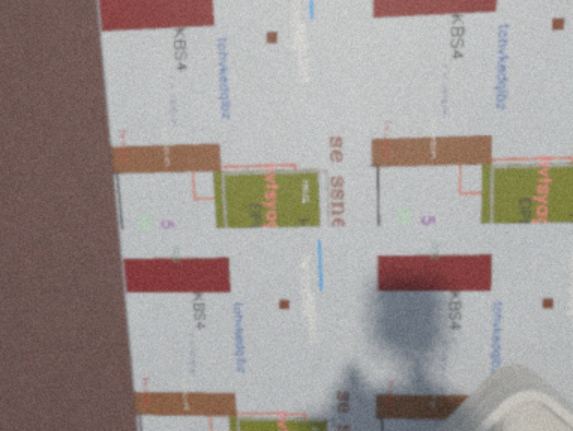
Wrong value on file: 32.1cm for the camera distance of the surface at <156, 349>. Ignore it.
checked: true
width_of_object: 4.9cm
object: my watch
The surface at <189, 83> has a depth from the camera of 36.5cm.
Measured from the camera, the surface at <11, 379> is 141.5cm away.
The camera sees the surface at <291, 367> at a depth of 38.3cm.
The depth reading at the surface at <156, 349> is 39.7cm.
